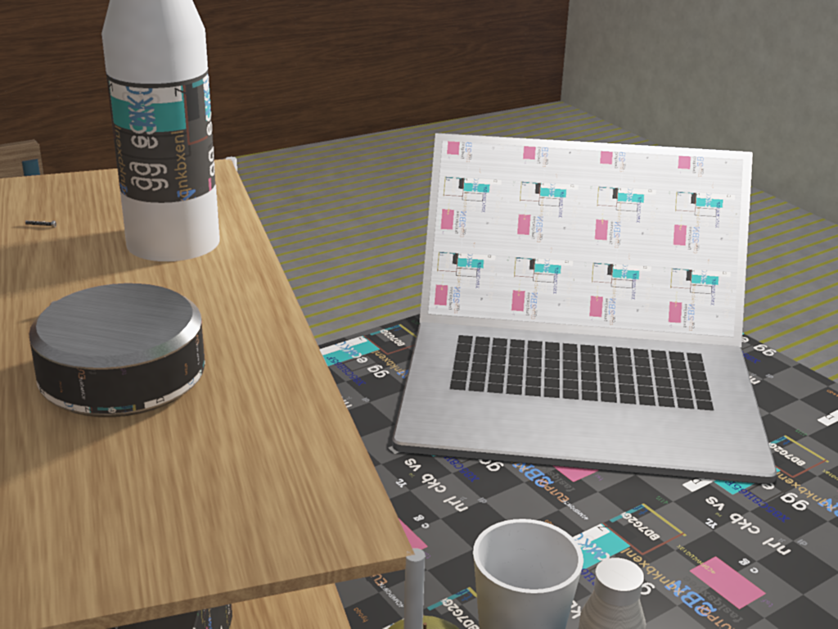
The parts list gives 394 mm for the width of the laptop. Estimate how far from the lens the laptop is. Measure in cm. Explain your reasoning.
Physical span ≈ 39.4 cm (from the question)
Opposite edges: (422, 288), (743, 316)
Span in the image = sqrt((743 - 422)^2 + (316 - 288)^2) = 322 px
Focal length ≈ 1090 px
Depth = focal length * physical span / span in the image = 1090 * 39.4 / 322 = 133.4 cm
